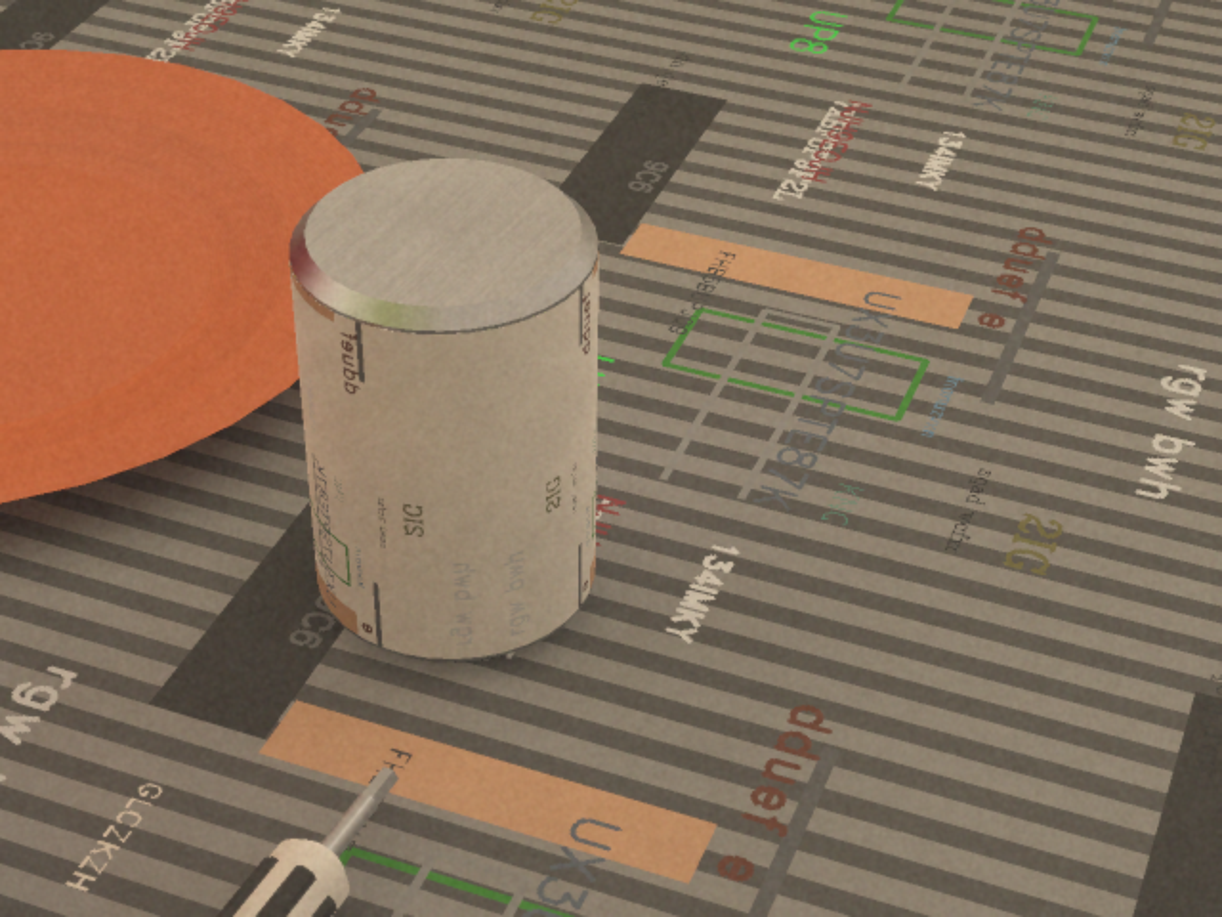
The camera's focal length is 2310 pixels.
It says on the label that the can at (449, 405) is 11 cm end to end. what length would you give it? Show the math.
Real span = 11.0 cm (from the question)
Answer: 11.0 cm
